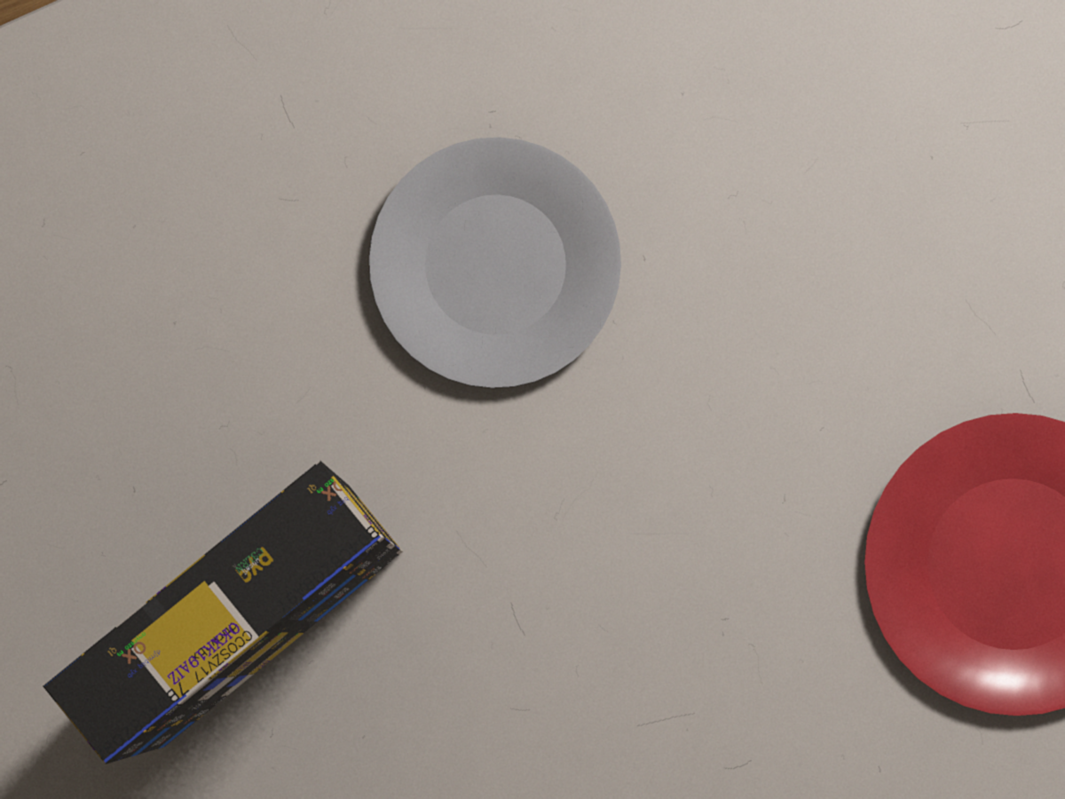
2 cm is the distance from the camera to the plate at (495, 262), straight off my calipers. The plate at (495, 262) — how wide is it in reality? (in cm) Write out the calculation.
2 cm can't be right, so I'll go by the picture.
Depth ≈ 205.4 cm
Opposite edges: (383, 206), (606, 317)
Apparent span = sqrt((606 - 383)^2 + (317 - 206)^2) = 249 px
Focal length ≈ 3200 px
Actual span = depth * apparent span / focal length = 205.4 * 249 / 3200 = 16.0 cm
